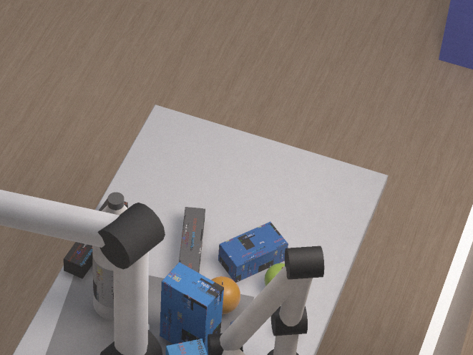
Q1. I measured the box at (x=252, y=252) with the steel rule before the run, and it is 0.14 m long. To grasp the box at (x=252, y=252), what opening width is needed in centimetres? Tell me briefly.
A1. 9 centimetres wide.

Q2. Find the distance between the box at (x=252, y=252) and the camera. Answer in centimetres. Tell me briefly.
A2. 342 centimetres from the camera.

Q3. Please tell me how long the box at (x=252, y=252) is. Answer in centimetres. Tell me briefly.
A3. According to the information above, 14 centimetres.

